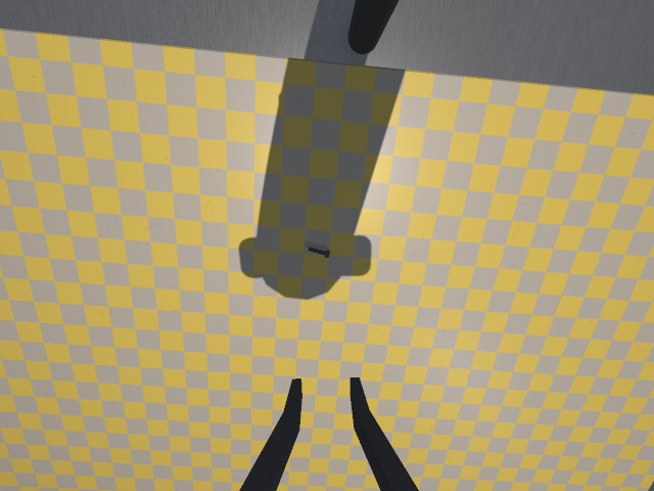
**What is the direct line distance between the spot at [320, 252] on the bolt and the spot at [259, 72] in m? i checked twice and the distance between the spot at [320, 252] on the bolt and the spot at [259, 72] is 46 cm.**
0.46 metres

